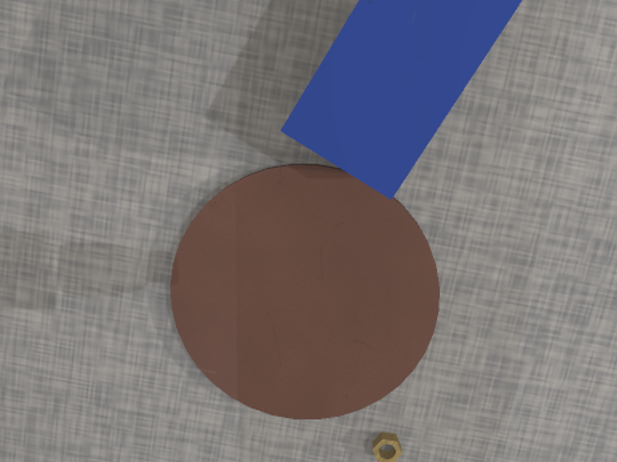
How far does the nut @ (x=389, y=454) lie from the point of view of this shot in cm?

~24.3 centimetres.

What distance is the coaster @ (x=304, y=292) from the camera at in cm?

~22.8 centimetres.

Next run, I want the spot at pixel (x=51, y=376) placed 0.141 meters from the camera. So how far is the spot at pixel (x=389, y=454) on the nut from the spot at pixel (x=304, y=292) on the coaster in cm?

~7.2 centimetres.

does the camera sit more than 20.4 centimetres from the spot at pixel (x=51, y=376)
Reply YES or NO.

YES.

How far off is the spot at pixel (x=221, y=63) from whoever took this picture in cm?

~21.3 centimetres.

